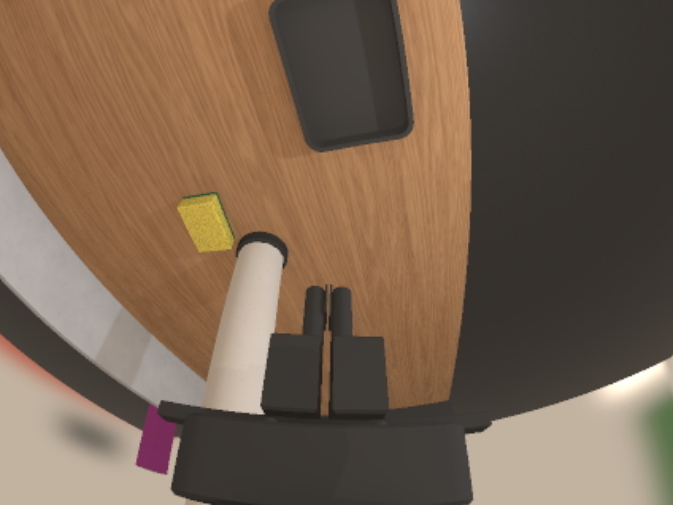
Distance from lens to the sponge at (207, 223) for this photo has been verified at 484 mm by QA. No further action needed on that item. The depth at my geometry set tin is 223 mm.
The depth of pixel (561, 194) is 1267 mm.
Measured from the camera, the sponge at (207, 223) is 484 mm away.
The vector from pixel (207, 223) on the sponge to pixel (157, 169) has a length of 117 mm.
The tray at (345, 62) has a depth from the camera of 350 mm.
